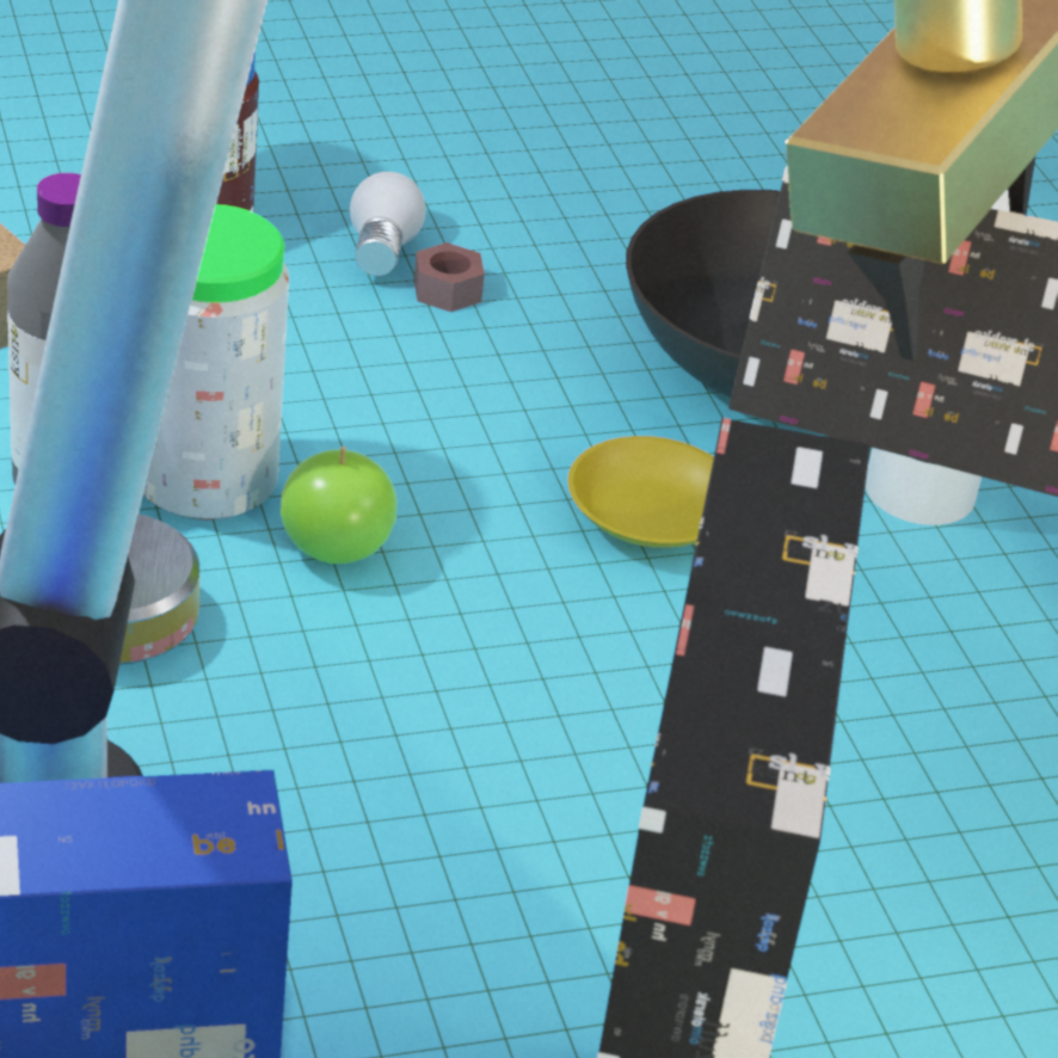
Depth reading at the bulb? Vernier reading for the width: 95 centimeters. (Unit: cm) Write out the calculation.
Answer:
95 centimeters can't be right, so I'll go by the picture.
Actual size ~ 4.4 cm
Opposite edges: (351, 201), (409, 240)
Size in pixels = sqrt((409 - 351)**2 + (240 - 201)**2) = 70 px
Focal length ~ 2680 px
Distance = focal length * actual size / size in pixels = 2680 * 4.4 / 70 = 168.5 cm
